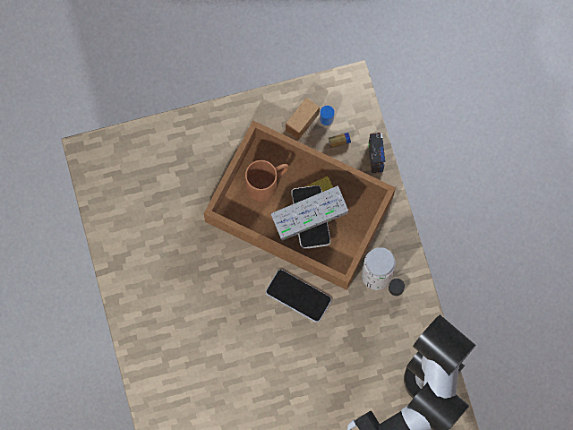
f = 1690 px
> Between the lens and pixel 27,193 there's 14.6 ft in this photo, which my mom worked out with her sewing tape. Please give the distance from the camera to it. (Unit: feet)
14.6 ft
